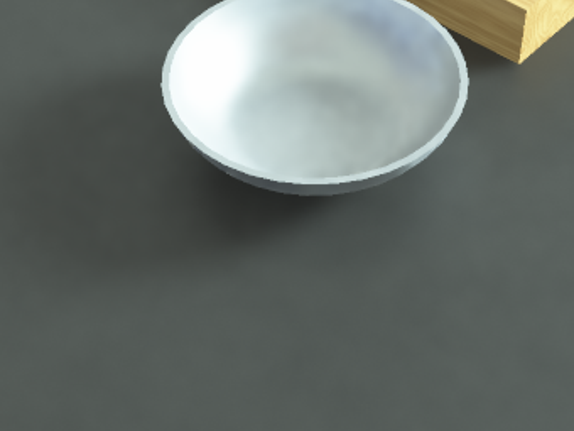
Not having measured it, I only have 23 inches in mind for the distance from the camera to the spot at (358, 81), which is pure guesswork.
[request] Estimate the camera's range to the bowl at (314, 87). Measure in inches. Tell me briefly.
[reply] About 22.3 inches from the camera.
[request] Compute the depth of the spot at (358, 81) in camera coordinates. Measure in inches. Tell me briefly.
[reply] Somewhere near 22.4 inches.
